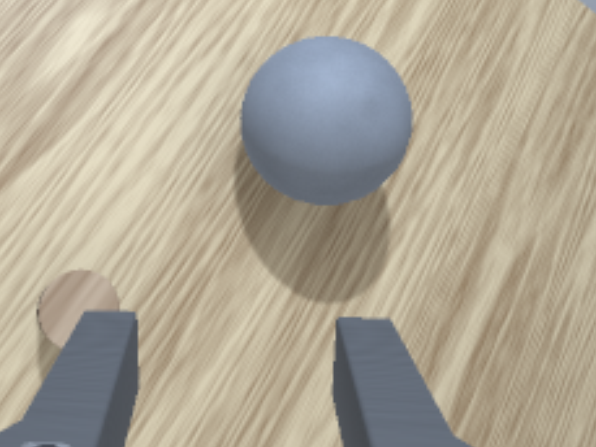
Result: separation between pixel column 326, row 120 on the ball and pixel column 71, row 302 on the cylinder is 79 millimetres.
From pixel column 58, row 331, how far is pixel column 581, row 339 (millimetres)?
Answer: About 177 millimetres
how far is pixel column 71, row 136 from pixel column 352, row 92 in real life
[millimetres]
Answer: About 82 millimetres
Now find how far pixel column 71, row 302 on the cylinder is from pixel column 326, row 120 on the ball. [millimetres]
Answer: 79 millimetres
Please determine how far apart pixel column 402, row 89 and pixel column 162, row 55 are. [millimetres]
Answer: About 74 millimetres
